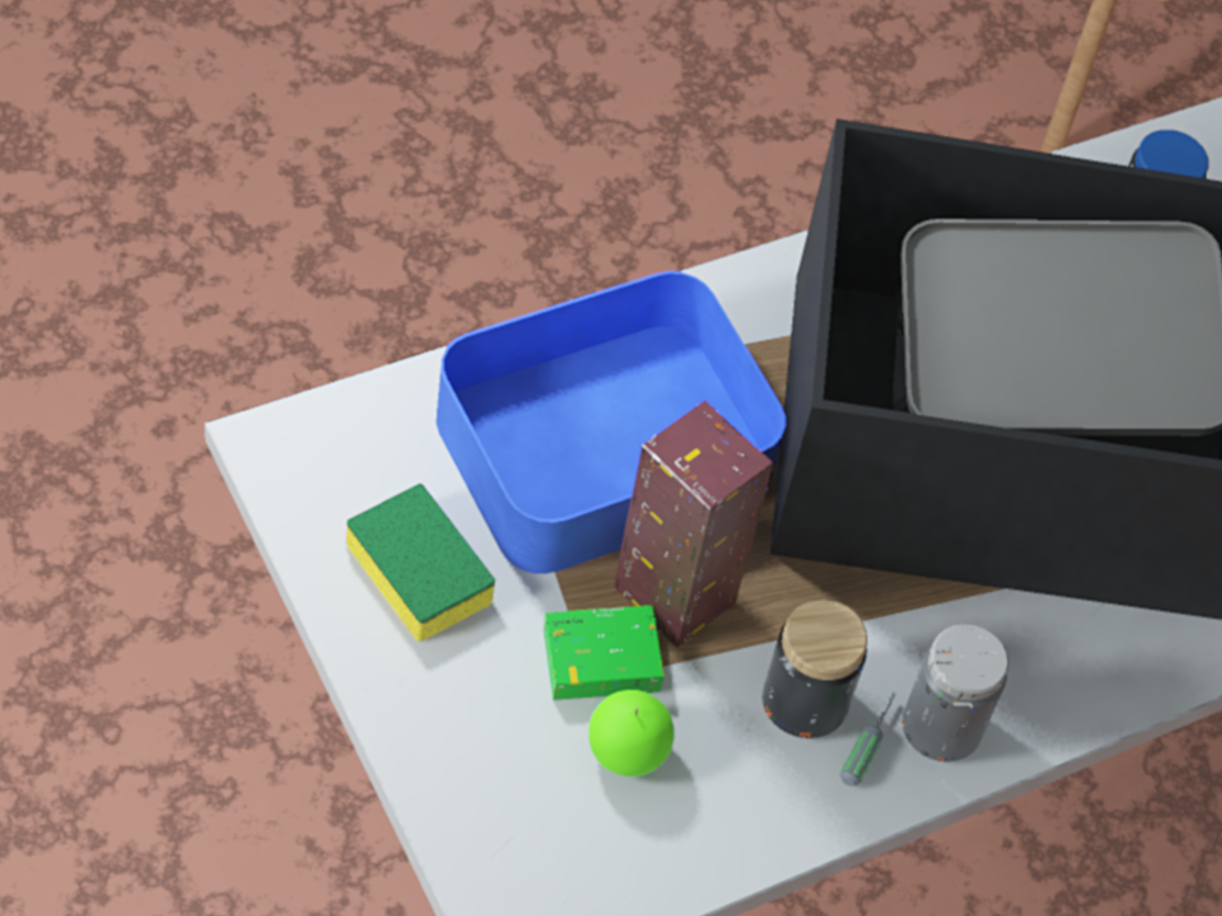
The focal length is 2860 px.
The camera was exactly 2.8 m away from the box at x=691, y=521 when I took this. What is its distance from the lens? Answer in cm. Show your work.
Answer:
Distance from the camera ~ 280.0 cm, as given
There's nothing to calculate: the depth is 280.0 cm.
